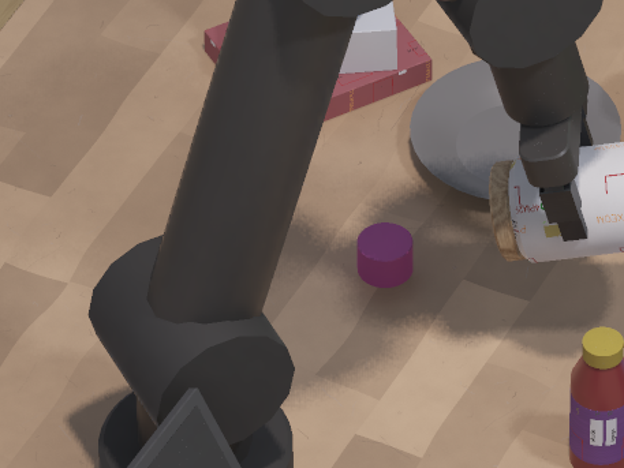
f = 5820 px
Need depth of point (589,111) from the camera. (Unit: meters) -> 4.55 m
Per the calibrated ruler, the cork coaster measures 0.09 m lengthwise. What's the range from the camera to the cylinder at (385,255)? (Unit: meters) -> 4.42 m
